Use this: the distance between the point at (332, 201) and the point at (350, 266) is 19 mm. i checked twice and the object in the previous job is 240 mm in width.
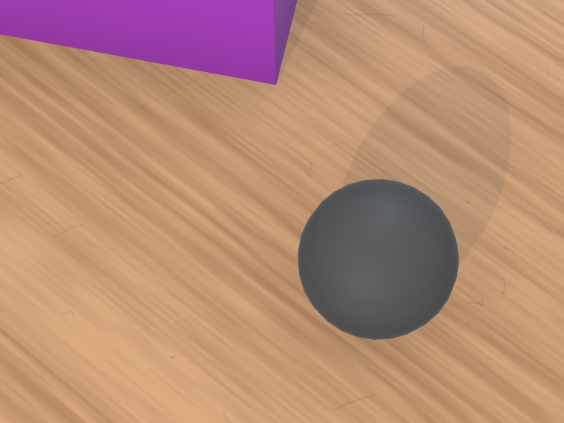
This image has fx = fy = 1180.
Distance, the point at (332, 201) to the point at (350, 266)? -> According to the information above, 19 mm.
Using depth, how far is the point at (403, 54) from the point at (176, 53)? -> I get 64 mm.
